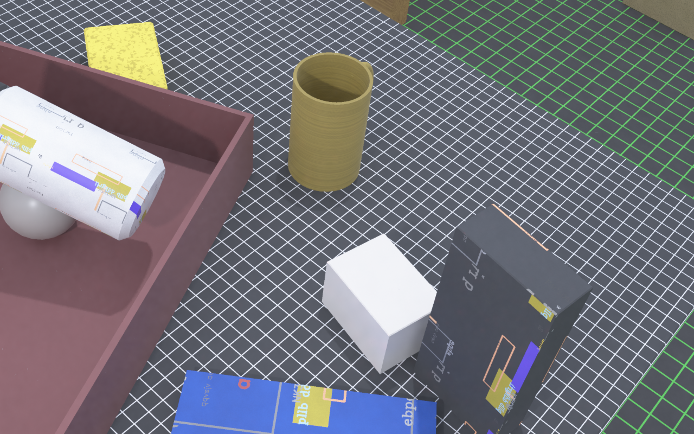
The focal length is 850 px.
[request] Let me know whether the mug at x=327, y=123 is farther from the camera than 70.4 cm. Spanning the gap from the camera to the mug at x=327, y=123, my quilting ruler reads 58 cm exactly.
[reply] No.
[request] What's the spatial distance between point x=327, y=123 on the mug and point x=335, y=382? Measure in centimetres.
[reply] Approximately 17.5 cm.
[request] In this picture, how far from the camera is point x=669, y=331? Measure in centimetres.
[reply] Approximately 57.8 cm.
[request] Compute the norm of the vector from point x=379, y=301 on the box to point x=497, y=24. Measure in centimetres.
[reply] Approximately 142.6 cm.
